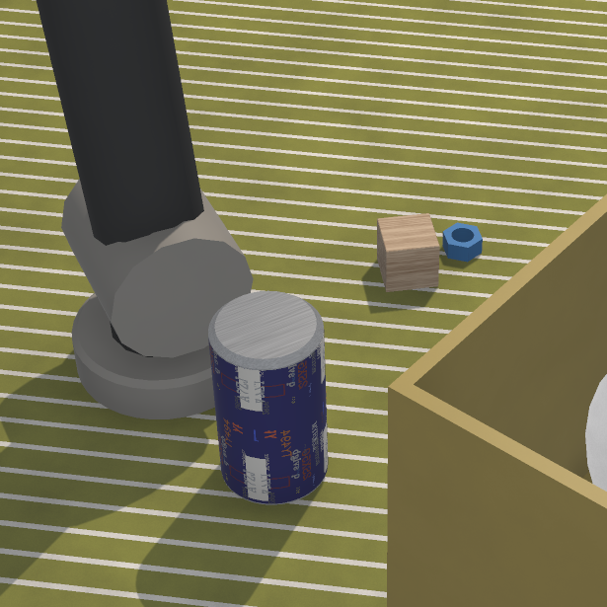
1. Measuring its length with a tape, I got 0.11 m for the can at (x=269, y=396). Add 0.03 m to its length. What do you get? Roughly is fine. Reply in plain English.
Going by the figure you gave, it's 0.14 m.
